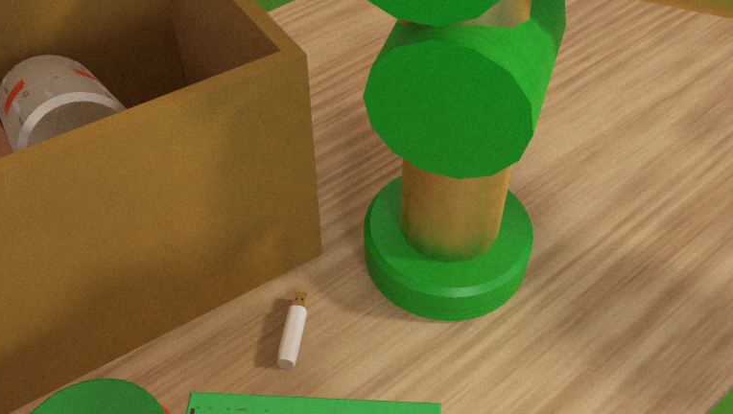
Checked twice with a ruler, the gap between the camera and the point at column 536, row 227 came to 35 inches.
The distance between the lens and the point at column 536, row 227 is 35 inches.
